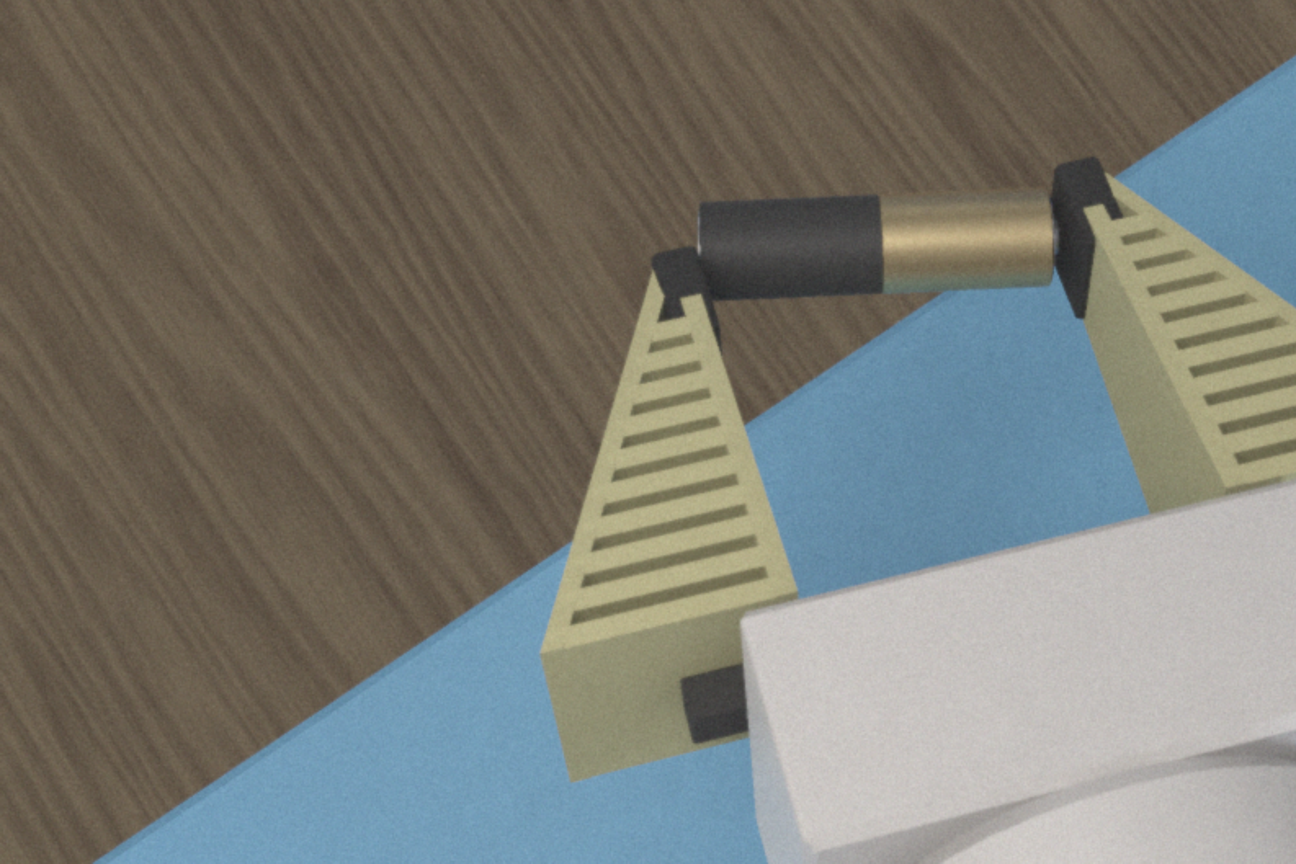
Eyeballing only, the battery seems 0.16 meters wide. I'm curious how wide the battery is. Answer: 0.014 meters
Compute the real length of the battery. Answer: 0.05 meters
